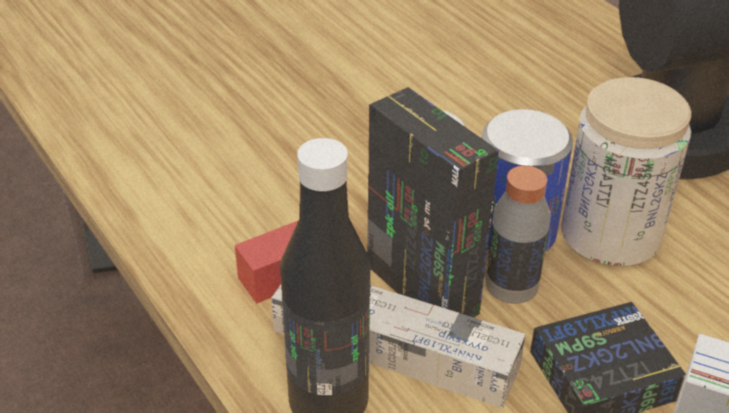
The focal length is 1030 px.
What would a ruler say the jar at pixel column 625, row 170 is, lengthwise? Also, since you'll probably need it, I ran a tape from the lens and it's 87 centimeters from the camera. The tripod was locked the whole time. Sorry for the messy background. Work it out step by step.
Distance = 87.0 cm (from the question)
Edges: (607, 264), (644, 79)
Size in the image = √((644 − 607)² + (264 − 79)²) = 189 px
True size = distance × size in the image / focal length = 87.0 × 189 / 1030 = 16.0 cm
